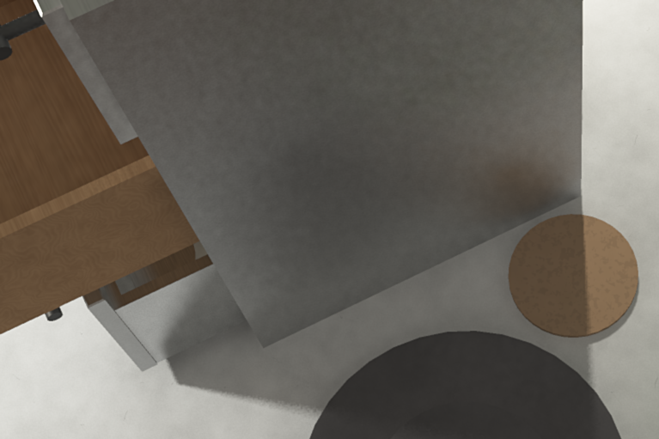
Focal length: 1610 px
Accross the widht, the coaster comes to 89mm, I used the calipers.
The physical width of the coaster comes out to 89mm.
